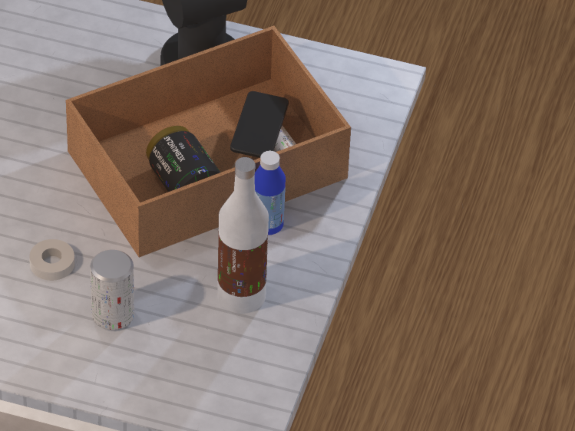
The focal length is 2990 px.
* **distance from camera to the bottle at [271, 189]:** 4.71 meters.
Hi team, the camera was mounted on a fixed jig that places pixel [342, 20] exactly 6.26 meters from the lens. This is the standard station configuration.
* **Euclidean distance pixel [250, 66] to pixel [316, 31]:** 1.28 meters.
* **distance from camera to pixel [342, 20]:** 6.26 meters.
